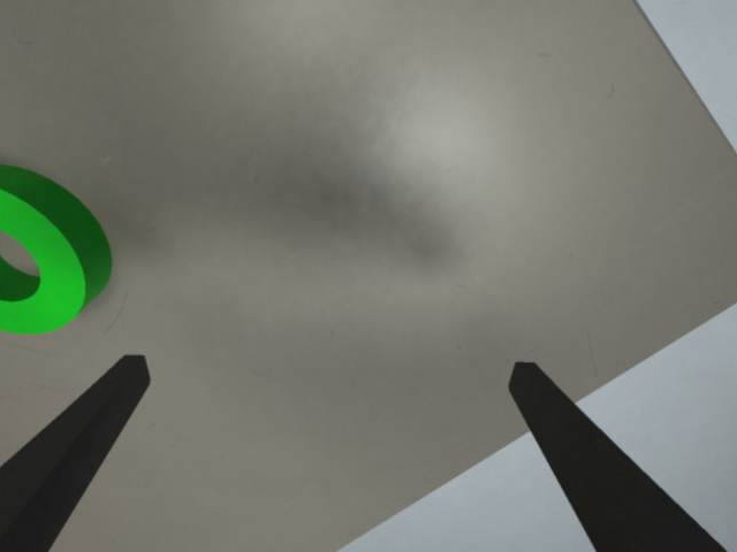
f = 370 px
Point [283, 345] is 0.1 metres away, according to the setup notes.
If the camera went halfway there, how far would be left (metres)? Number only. 0.05
